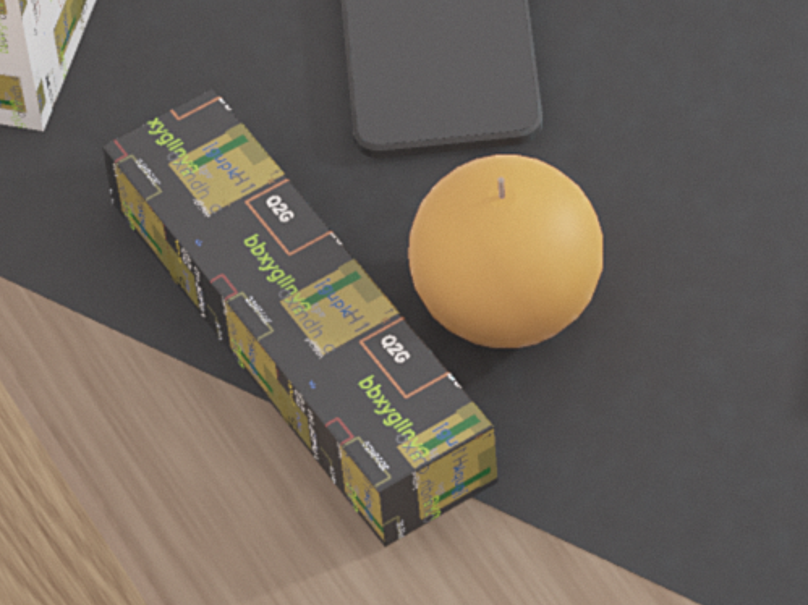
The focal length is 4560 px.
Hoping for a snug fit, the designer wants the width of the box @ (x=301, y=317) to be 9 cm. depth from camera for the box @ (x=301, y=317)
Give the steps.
True size ≈ 5.9 cm
Opposite edges: (239, 361), (360, 266)
Size in the image = √((360 − 239)² + (361 − 266)²) = 154 px
Distance from the camera = focal length × true size ÷ size in the image = 4560 × 5.9 ÷ 154 = 174.7 cm
